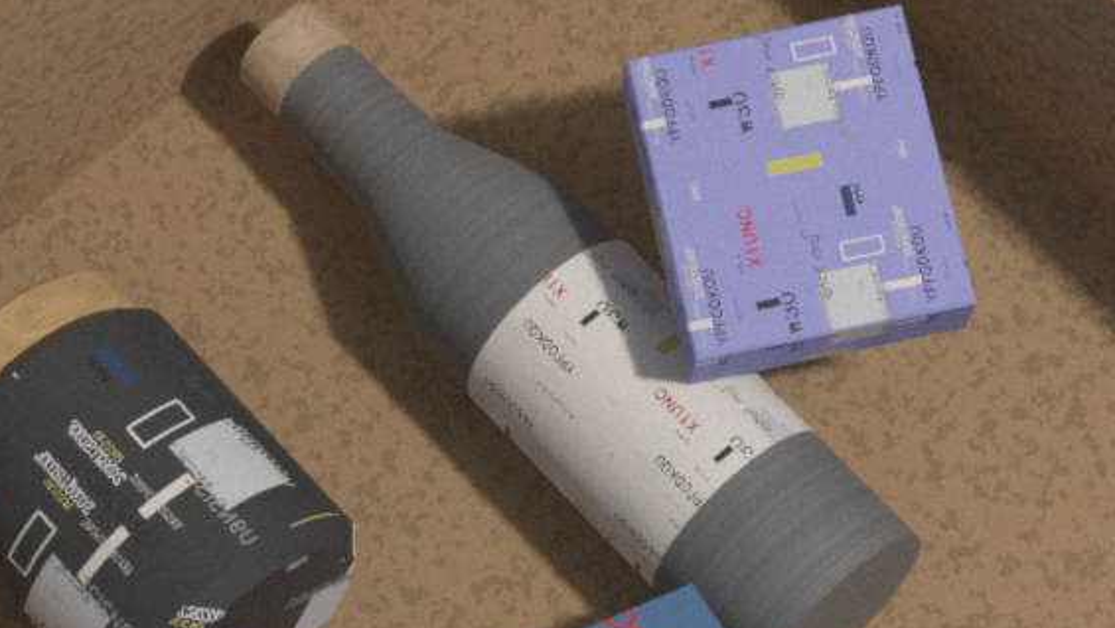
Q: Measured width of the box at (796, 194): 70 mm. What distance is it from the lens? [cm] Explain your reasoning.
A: True span ≈ 7.0 cm (your figure)
Opposite edges: (653, 226), (938, 160)
Span in the image = √((938 - 653)² + (226 - 160)²) = 293 px
Focal length ≈ 4140 px
Depth = focal length × true span / span in the image = 4140 × 7.0 / 293 = 98.9 cm
